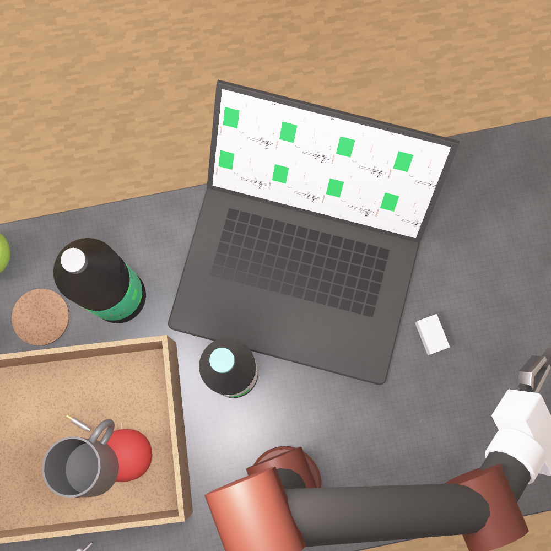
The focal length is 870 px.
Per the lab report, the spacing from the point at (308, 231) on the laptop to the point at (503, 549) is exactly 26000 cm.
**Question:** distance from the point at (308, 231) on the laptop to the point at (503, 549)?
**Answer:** Roughly 122.5 cm. The 26000 cm figure must have the wrong number or unit.

